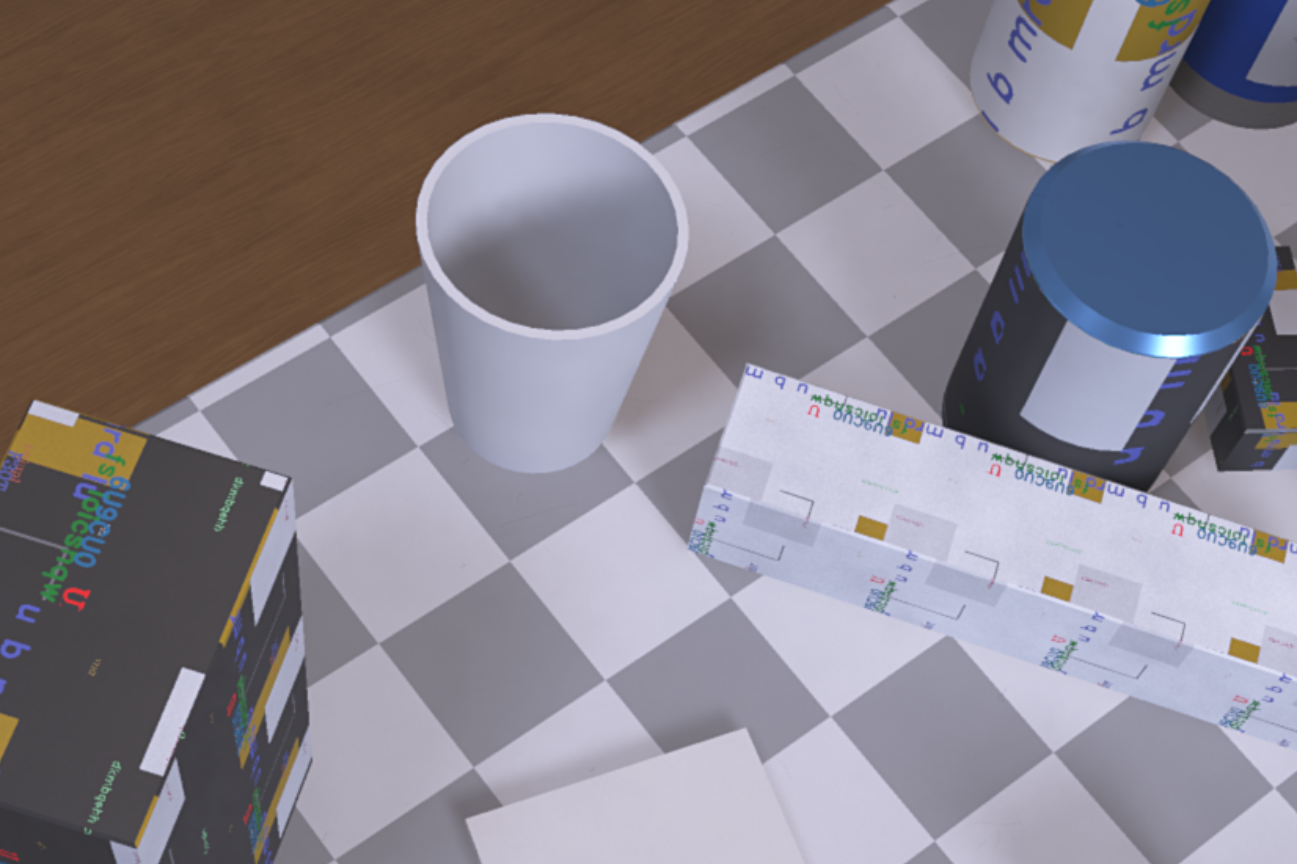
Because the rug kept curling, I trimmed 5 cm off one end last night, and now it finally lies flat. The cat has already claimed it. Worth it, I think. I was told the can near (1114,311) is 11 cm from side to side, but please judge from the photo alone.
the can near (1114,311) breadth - 7 cm
